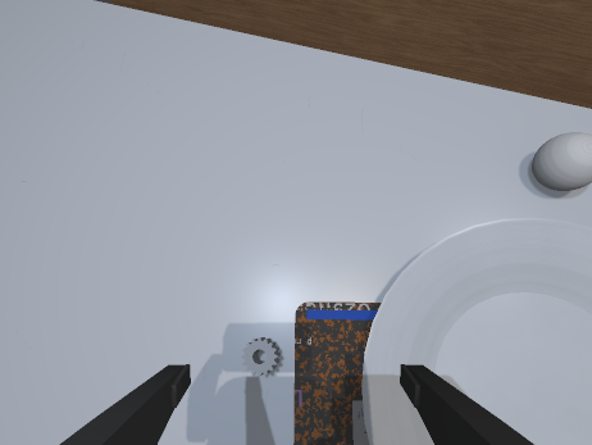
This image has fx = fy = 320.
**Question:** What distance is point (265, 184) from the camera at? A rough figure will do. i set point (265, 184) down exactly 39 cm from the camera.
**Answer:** 39 cm

